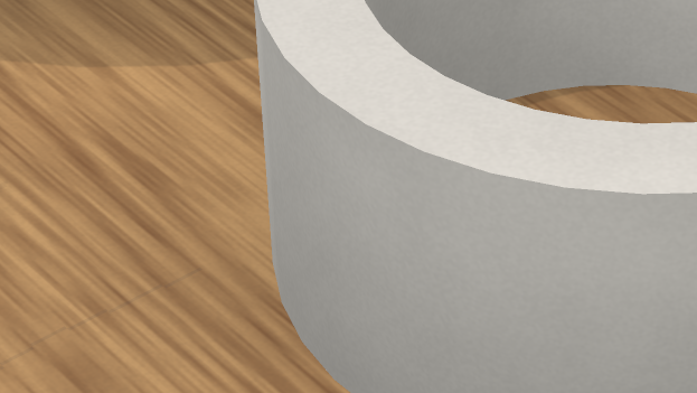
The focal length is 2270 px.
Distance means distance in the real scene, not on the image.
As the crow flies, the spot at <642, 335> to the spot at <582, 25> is 9.1 centimeters.
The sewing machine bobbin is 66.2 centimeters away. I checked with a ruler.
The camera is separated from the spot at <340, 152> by 28.3 centimeters.
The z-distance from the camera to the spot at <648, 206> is 26.4 centimeters.
